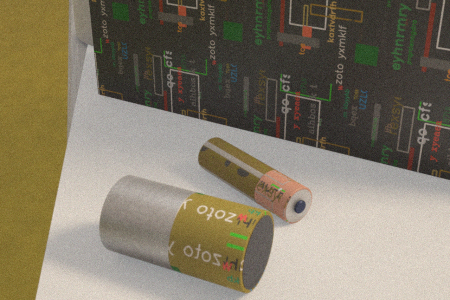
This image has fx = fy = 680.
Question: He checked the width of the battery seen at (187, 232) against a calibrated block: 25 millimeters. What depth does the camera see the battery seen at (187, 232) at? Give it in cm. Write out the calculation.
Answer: Physical size ~ 2.5 cm (given)
Edges: (174, 270), (197, 192)
Apparent size = sqrt((197 - 174)**2 + (270 - 192)**2) = 81 px
Distance = focal length * physical size / apparent size = 680 * 2.5 / 81 = 21.0 cm
